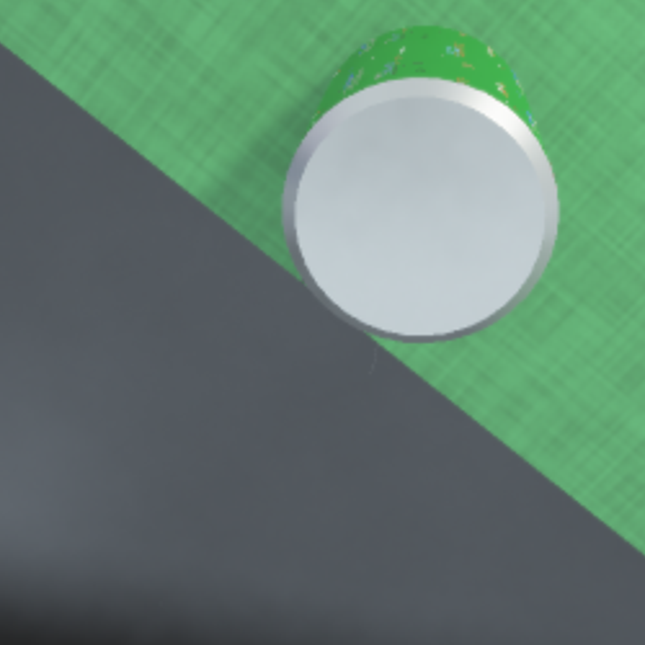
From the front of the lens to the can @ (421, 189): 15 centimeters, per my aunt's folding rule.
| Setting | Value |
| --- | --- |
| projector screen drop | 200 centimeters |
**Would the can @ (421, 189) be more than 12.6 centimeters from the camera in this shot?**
yes

